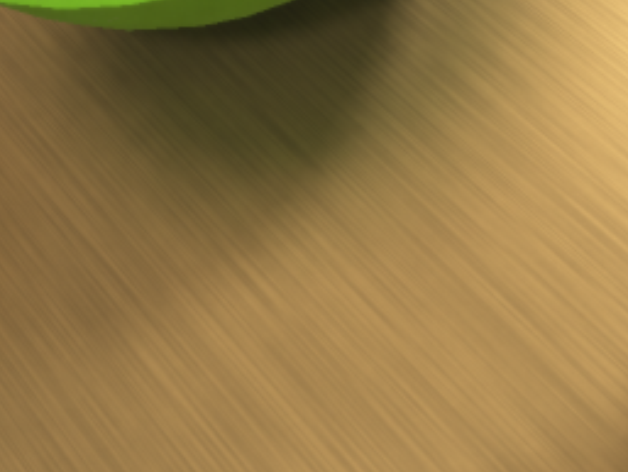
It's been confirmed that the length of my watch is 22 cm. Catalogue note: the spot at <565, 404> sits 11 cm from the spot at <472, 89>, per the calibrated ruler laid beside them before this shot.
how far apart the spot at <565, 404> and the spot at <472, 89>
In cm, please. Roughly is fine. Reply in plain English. The stated value is 11 cm.
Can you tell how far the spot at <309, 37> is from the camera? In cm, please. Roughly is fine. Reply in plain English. That's 29 cm.
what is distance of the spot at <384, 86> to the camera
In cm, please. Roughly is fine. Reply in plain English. That's 27 cm.
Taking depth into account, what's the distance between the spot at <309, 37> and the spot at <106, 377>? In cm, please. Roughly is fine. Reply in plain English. It comes to 13 cm.
